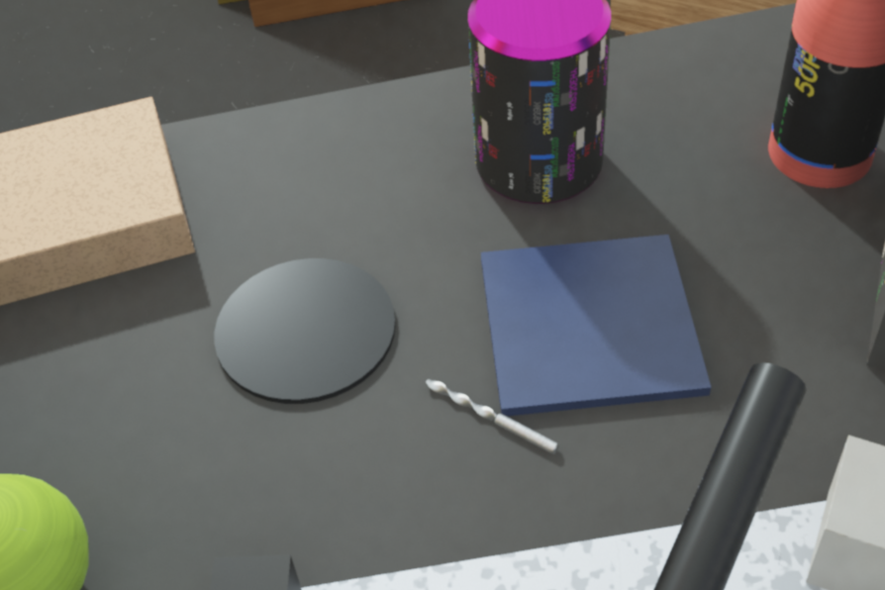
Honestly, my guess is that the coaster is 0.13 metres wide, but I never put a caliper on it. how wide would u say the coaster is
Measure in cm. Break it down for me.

Depth ≈ 61.2 cm
Edges: (214, 344), (394, 318)
Span in pixels = √((394 − 214)² + (344 − 318)²) = 182 px
Focal length ≈ 1190 px
Physical span = depth × span in pixels / focal length = 61.2 × 182 / 1190 = 9.4 cm
